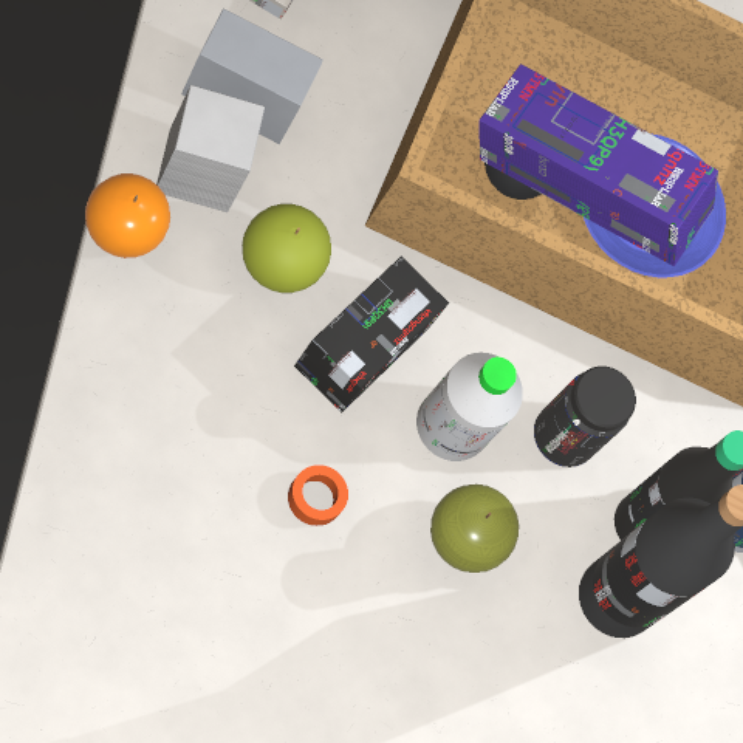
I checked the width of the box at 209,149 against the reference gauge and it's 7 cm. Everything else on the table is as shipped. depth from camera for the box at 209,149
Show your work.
Physical size = 7.0 cm (given)
Endpoints: (169, 137), (251, 160)
Apparent size = sqrt((251 - 169)^2 + (160 - 137)^2) = 85 px
Focal length ≈ 2760 px
Depth = focal length * physical size / apparent size = 2760 * 7.0 / 85 = 227.3 cm
